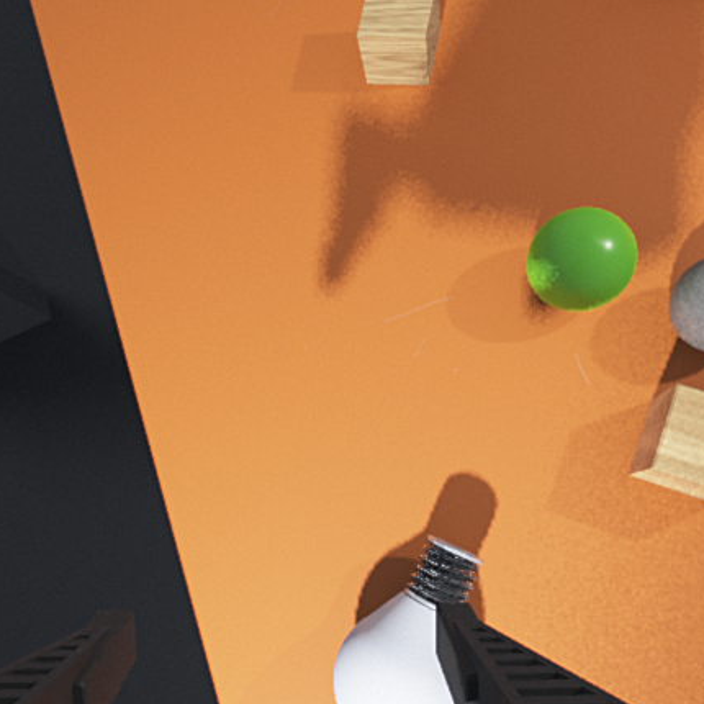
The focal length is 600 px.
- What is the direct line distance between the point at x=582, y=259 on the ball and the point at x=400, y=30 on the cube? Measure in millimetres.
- 154 mm.
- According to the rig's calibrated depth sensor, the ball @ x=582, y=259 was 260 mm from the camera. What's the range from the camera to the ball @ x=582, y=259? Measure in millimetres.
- 260 mm.
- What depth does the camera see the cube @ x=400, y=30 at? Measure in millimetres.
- 319 mm.
